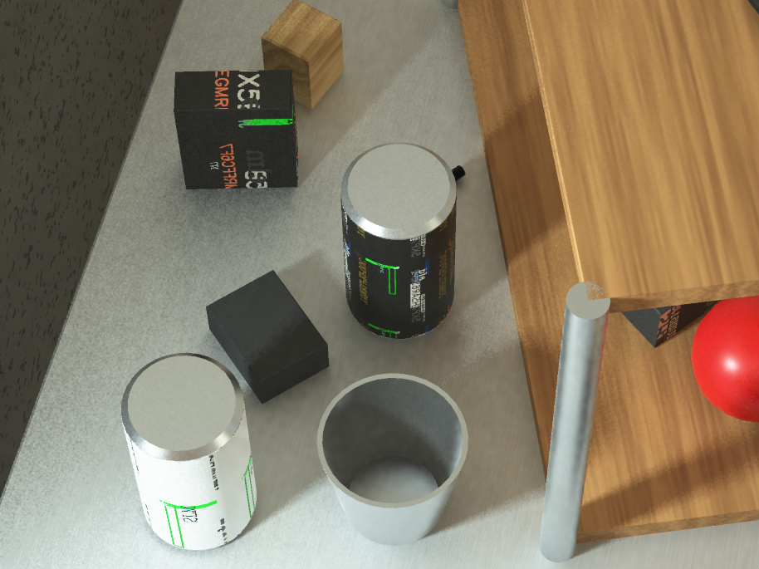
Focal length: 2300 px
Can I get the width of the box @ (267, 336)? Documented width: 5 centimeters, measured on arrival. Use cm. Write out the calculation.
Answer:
True size = 5.0 cm (your figure)
There's nothing to calculate: the width is 5.0 cm.
